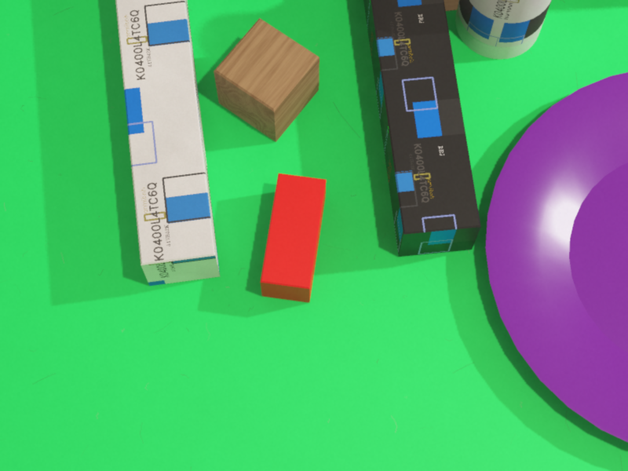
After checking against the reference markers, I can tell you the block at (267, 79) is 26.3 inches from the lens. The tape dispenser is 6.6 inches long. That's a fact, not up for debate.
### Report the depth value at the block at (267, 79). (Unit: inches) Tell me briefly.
The depth of the block at (267, 79) is 26.3 inches.

